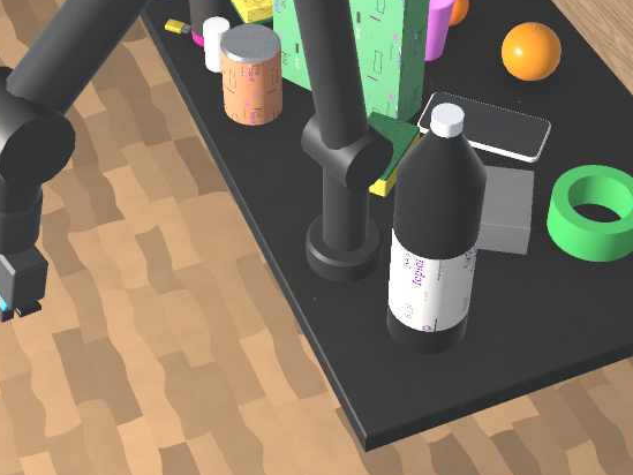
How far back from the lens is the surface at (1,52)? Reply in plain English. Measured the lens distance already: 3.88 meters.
No need to estimate: it's 3.88 meters.

